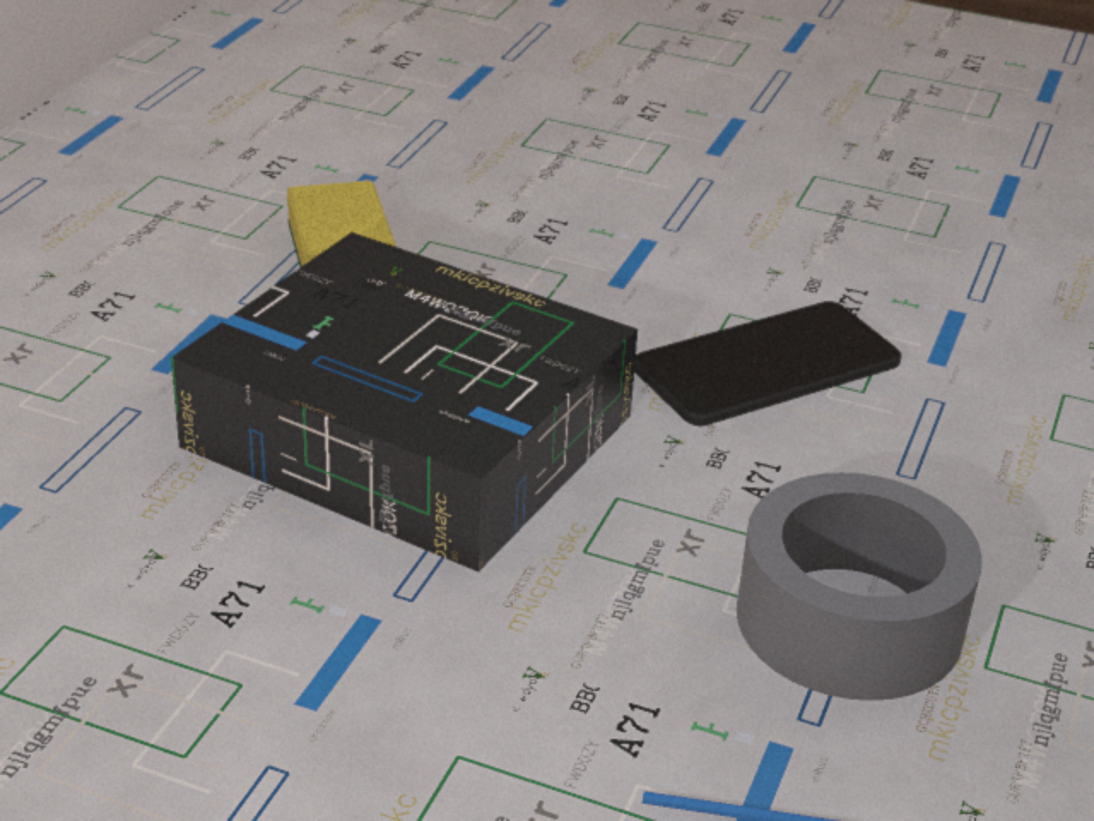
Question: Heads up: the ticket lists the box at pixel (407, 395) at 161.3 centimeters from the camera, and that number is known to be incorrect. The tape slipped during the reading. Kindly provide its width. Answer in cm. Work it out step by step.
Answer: Depth ≈ 93.2 cm
Endpoints: (232, 315), (585, 462)
Apparent span = √((585 - 232)² + (462 - 315)²) = 382 px
Focal length ≈ 1770 px
Physical span = depth × apparent span / focal length = 93.2 × 382 / 1770 = 20.1 cm
